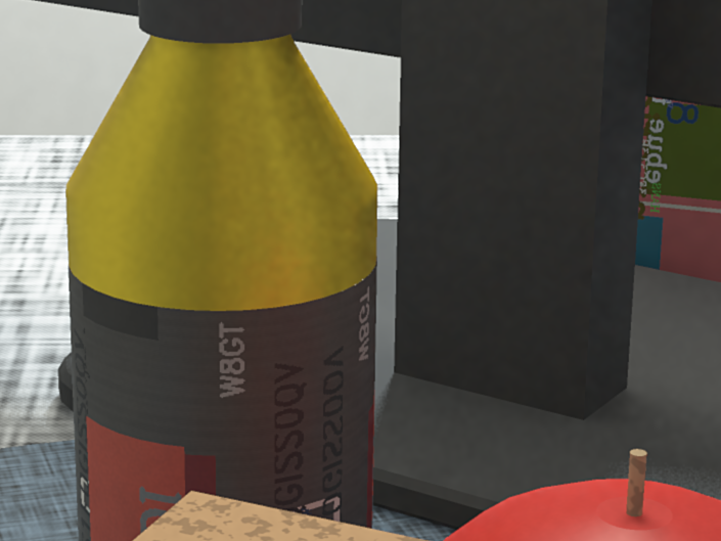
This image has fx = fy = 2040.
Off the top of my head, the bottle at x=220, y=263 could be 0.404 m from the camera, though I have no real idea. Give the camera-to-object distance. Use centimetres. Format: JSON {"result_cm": 35.9}
